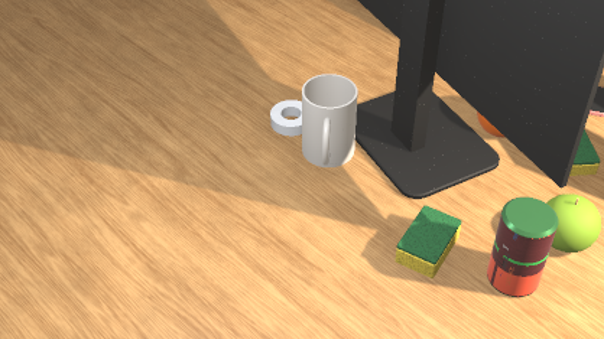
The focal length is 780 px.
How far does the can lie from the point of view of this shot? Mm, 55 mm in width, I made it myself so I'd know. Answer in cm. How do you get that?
Actual span = 5.5 cm (as stated)
Endpoints: (494, 240), (547, 253)
Span in pixels = √((547 − 494)² + (253 − 240)²) = 55 px
Depth = focal length × actual span ÷ span in pixels = 780 × 5.5 ÷ 55 = 78.0 cm
